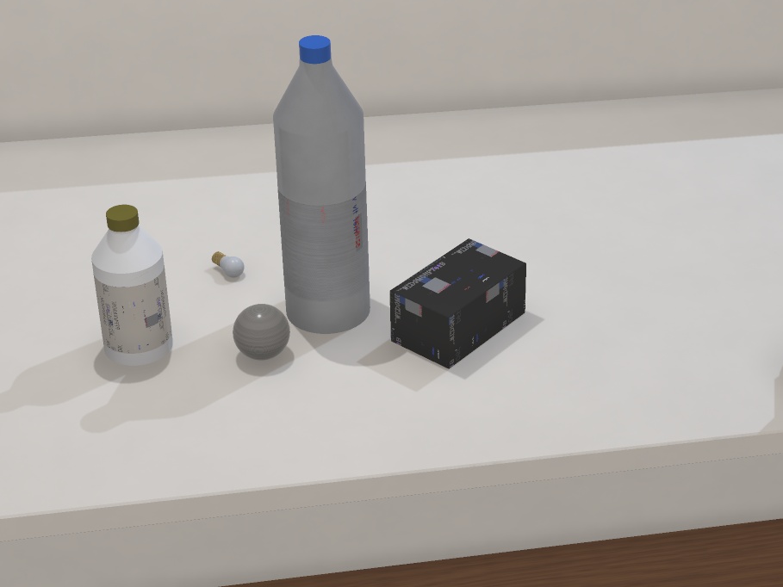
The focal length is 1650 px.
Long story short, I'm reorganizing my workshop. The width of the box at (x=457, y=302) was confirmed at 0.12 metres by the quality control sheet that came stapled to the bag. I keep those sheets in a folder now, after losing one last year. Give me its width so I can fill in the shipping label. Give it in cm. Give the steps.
Real span ≈ 12.0 cm, as given
So the width is 12.0 cm.
